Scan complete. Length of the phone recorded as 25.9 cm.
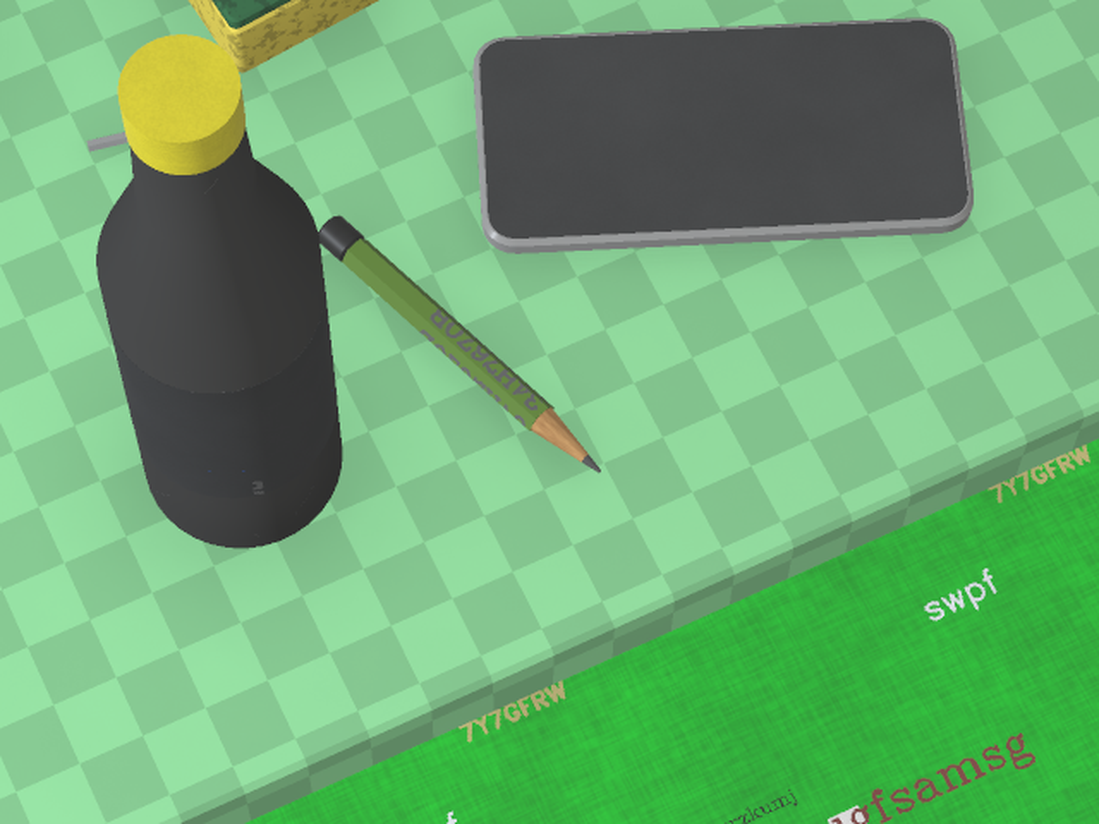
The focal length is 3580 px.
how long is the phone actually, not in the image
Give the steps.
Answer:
Physical size ≈ 25.9 cm (as stated)
No estimate is needed, so the answer is 25.9 cm.
